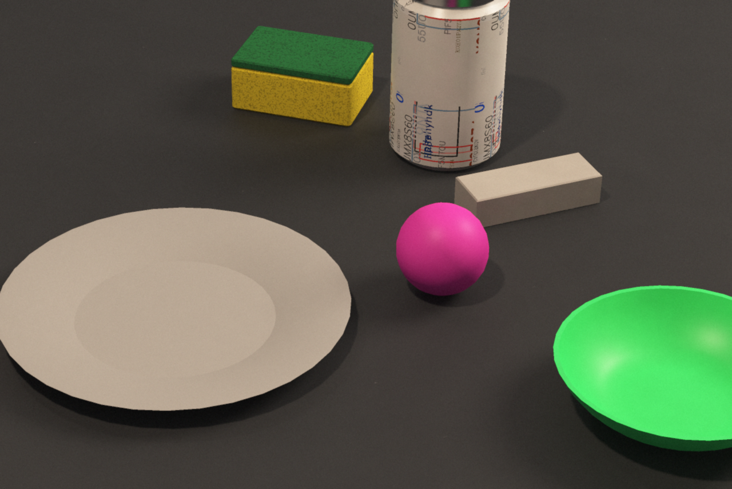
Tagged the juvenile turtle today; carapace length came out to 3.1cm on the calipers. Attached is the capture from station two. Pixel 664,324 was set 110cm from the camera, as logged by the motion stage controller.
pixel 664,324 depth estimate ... 110cm
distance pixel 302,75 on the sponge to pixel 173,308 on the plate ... 26cm
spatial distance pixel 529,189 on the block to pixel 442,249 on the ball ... 12.8cm
